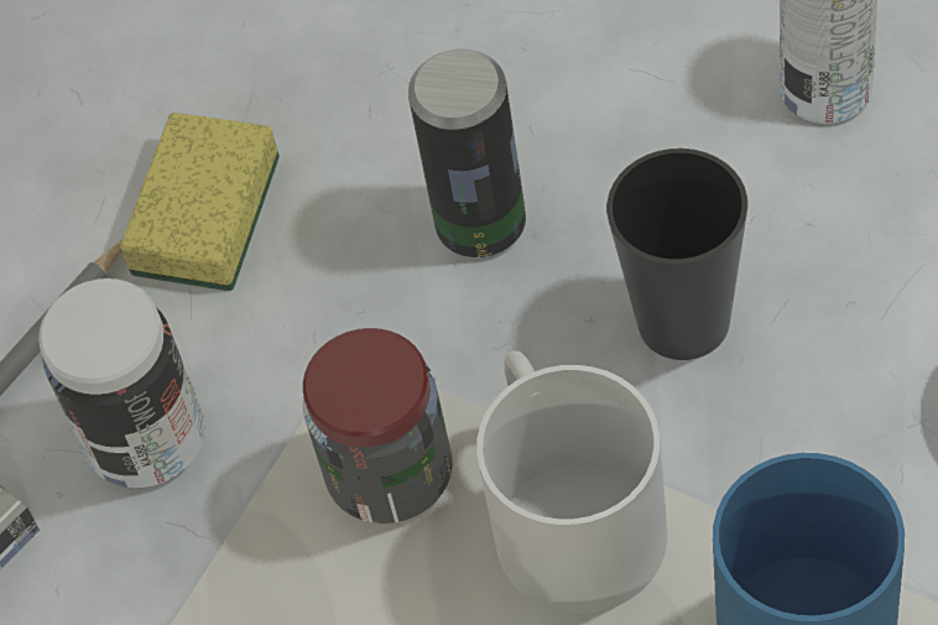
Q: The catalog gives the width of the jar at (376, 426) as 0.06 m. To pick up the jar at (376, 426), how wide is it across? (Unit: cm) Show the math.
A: Physical span ≈ 6.0 cm (from the question)
There's nothing to calculate: the width is 6.0 cm.
